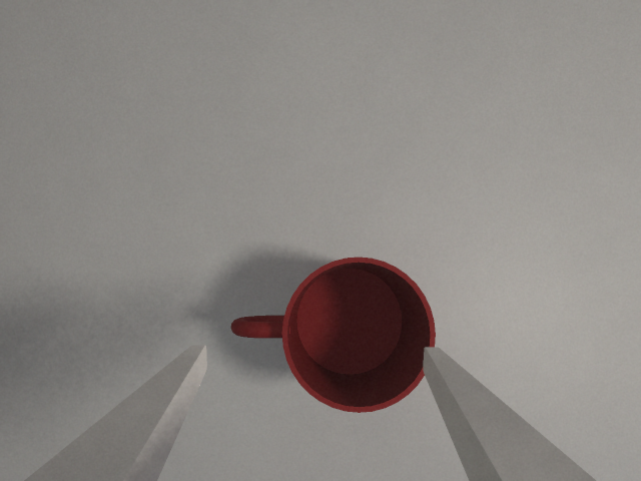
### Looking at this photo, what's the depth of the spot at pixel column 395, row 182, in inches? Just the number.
14.5

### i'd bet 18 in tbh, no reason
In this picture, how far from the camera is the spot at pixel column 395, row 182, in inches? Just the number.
14.5

